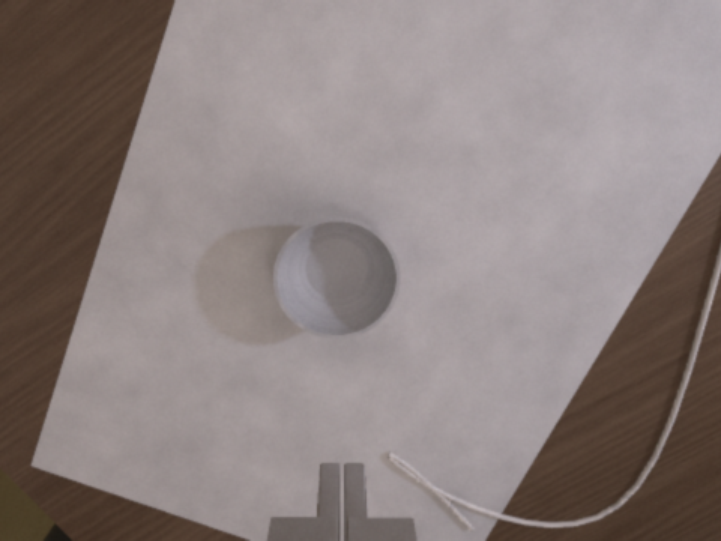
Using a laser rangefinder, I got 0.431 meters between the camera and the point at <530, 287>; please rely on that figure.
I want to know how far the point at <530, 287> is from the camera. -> 0.431 meters
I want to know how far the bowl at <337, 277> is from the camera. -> 0.417 meters
